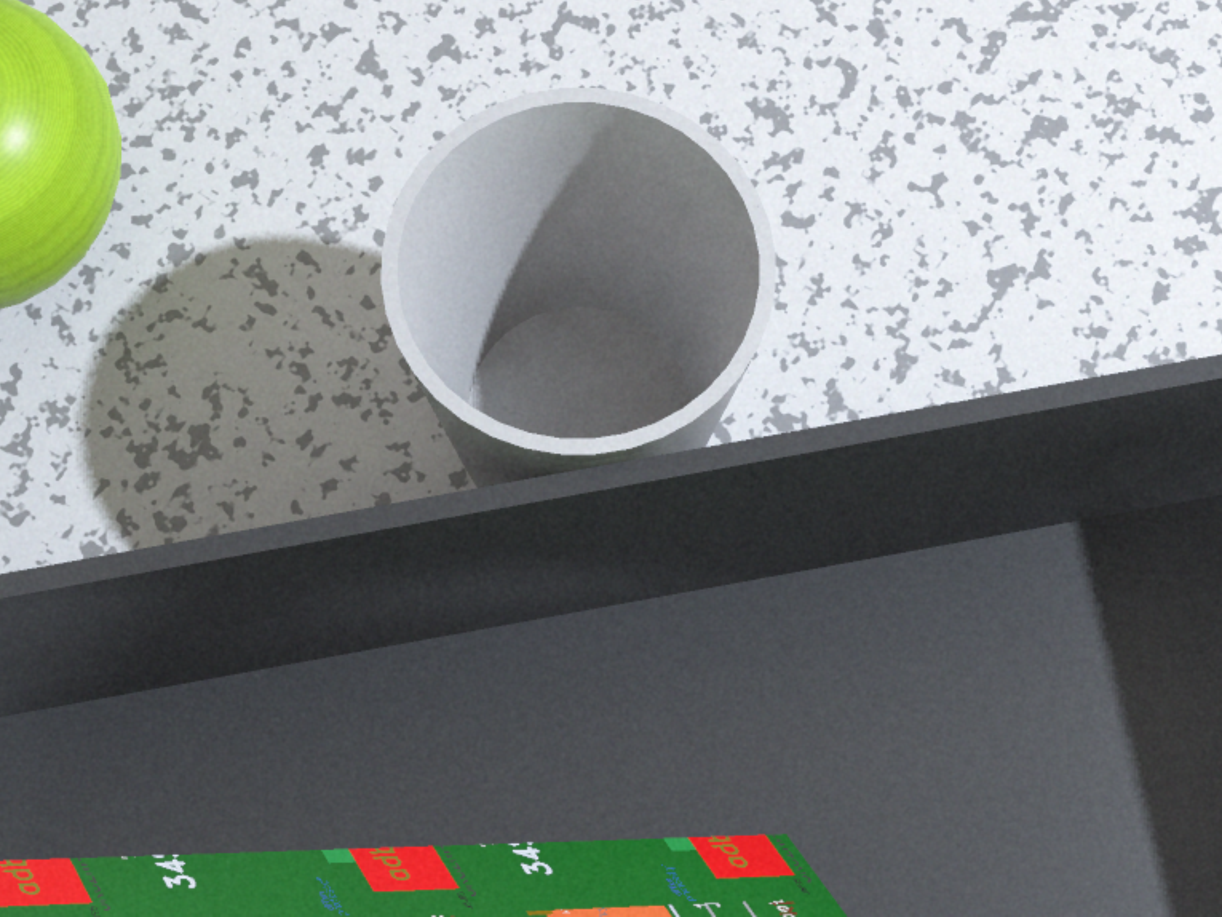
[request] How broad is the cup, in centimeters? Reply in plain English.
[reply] Close to 7.1 centimeters.
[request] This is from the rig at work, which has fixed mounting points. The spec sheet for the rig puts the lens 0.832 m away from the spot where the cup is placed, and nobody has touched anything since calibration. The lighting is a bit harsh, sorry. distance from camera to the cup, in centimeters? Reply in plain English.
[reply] It's 83.2 centimeters away.
